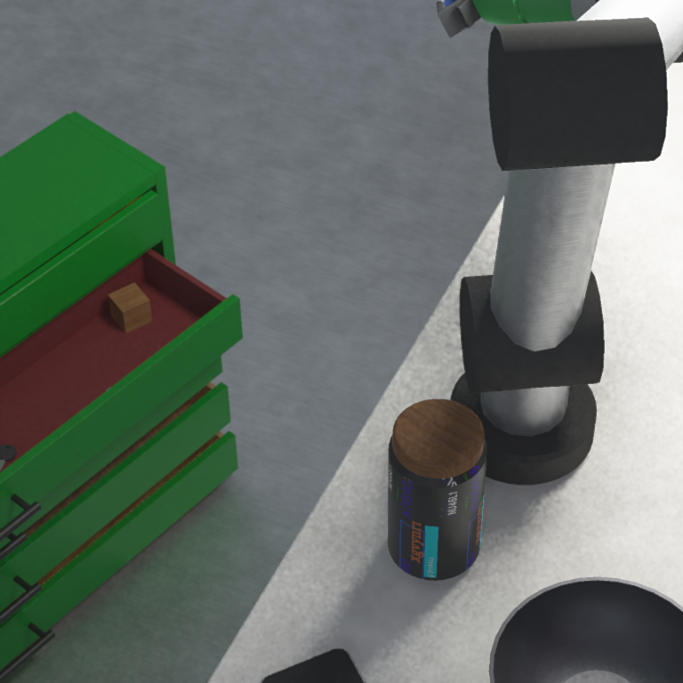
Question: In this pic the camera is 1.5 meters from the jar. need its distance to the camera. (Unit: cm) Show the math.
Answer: Distance from the camera = 150.0 cm (given)
No estimate is needed, so the answer is 150.0 cm.
